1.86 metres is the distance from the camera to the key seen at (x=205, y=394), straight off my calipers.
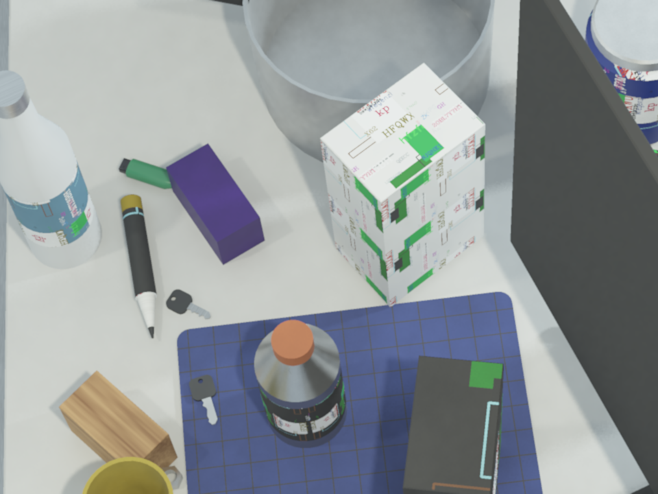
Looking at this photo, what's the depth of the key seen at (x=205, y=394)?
1.86 metres

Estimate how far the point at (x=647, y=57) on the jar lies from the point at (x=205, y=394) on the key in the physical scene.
0.54 metres

